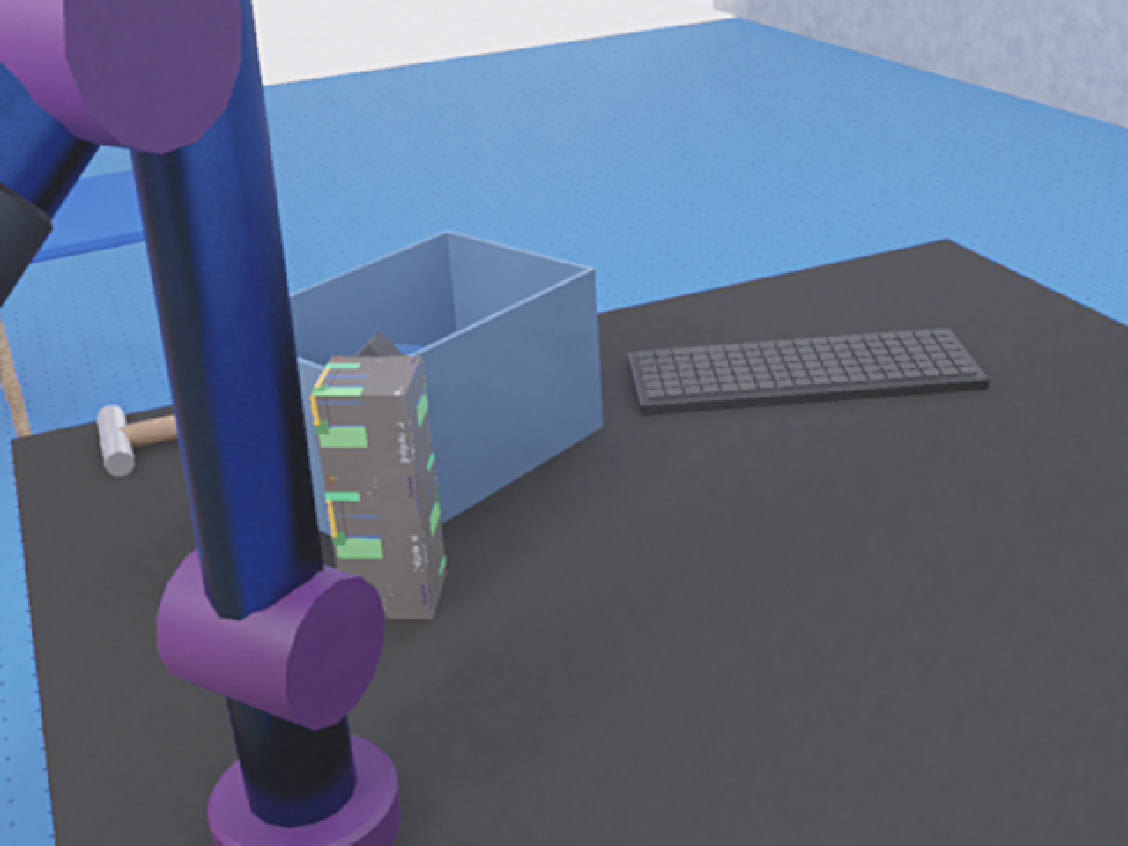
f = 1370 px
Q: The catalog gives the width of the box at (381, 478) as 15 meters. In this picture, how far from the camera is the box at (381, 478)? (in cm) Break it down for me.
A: 15 meters can't be right, so I'll go by the picture.
Physical span ≈ 9.0 cm
Edges: (326, 494), (437, 481)
Span in pixels = √((437 - 326)² + (494 - 481)²) = 112 px
Depth = focal length · physical span / span in pixels = 1370 · 9.0 / 112 = 110.1 cm
